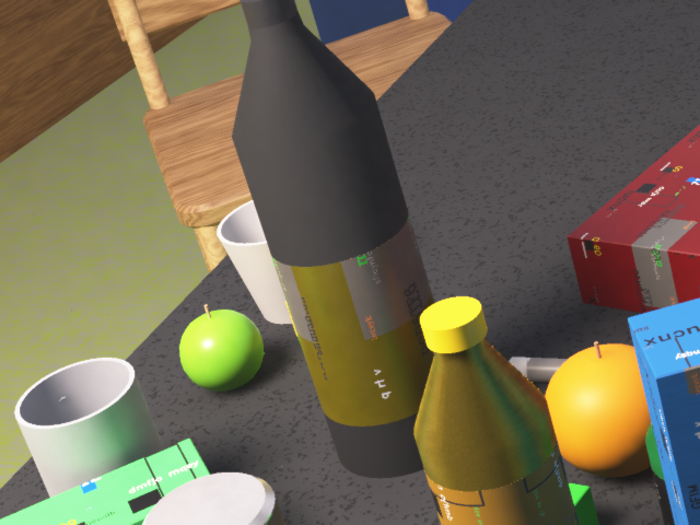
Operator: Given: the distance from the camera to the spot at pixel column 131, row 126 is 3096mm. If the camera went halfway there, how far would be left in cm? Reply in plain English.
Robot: That comes to 154.8 centimeters.
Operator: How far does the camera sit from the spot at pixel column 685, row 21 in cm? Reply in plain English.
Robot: 135.4 centimeters from the camera.
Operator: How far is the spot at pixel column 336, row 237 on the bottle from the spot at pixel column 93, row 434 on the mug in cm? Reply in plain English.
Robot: 16 centimeters
